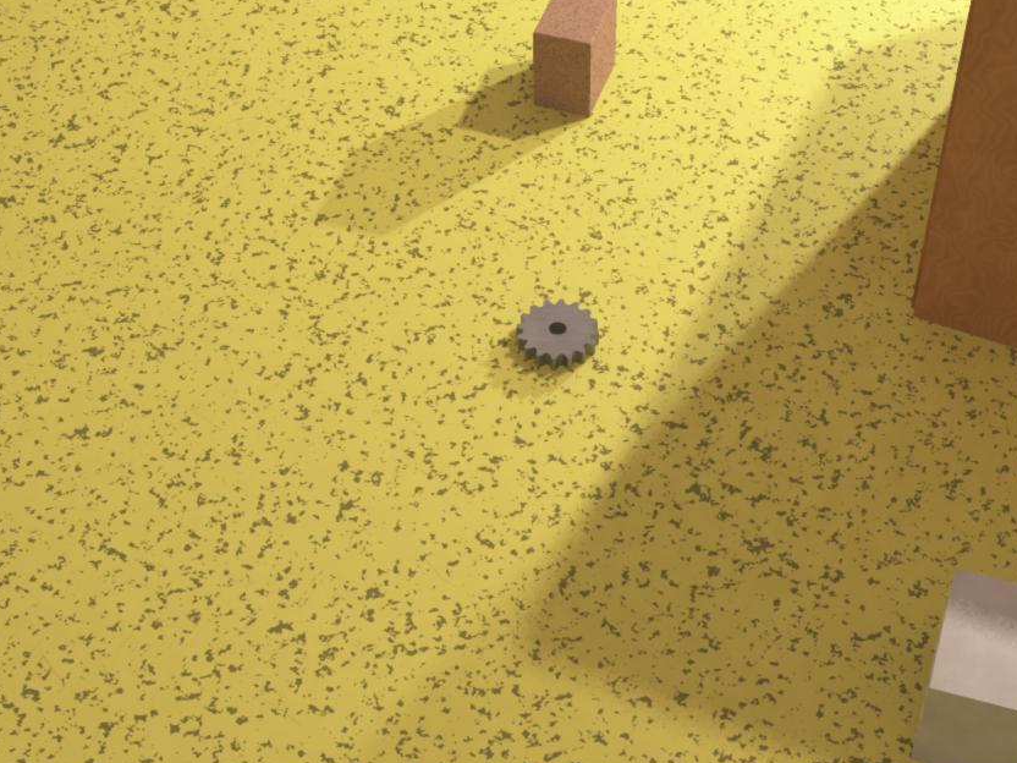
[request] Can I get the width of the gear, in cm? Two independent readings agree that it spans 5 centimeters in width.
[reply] 5 centimeters
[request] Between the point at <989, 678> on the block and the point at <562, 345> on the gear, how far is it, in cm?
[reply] ~35.6 centimeters
